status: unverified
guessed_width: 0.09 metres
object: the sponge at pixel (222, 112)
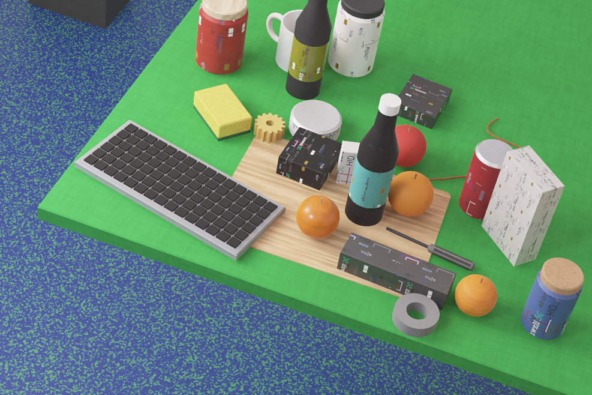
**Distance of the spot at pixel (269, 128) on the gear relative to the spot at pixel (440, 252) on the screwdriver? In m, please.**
0.35

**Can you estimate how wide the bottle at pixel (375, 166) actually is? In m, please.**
0.06

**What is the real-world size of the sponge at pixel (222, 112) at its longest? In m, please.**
0.1

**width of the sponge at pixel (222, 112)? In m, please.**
0.07

